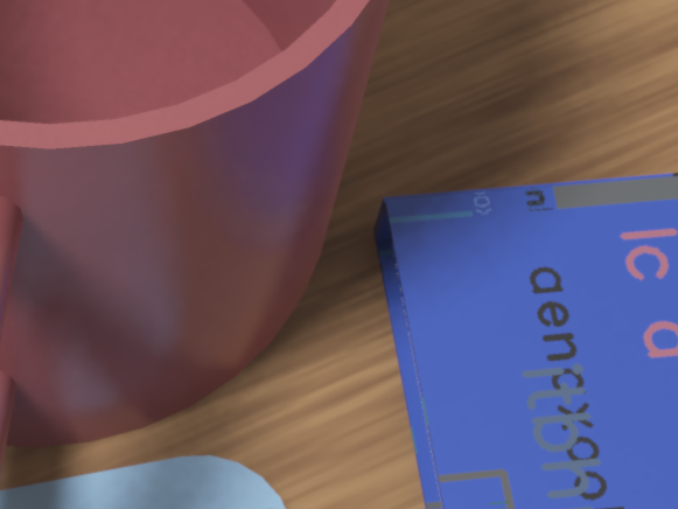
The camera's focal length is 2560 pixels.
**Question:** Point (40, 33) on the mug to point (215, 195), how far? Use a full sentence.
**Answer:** The vector from point (40, 33) on the mug to point (215, 195) has a length of 8.3 cm.

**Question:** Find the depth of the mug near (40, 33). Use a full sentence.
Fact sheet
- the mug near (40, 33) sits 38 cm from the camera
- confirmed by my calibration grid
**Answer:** Along the camera's viewing axis, the mug near (40, 33) is 38 cm out.

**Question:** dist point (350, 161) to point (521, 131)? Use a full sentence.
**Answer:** Measured in 3D, the distance from point (350, 161) to point (521, 131) is 2.7 cm.

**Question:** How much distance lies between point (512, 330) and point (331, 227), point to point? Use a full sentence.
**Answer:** The direct distance between point (512, 330) and point (331, 227) works out to 3.4 cm.

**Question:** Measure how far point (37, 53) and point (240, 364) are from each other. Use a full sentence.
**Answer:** A straight line from point (37, 53) to point (240, 364) would be 5.8 cm long.

